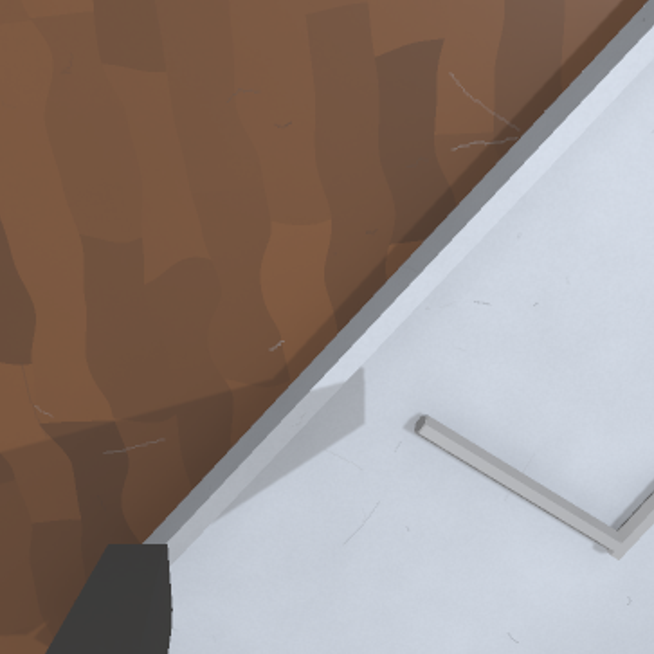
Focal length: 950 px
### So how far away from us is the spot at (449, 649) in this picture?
Depth: 23.7 cm.

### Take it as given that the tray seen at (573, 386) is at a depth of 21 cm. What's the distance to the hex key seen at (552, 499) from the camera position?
It's 21.7 cm away.

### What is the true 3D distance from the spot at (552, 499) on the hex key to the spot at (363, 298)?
I get 6.4 cm.

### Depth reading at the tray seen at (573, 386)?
21 cm.

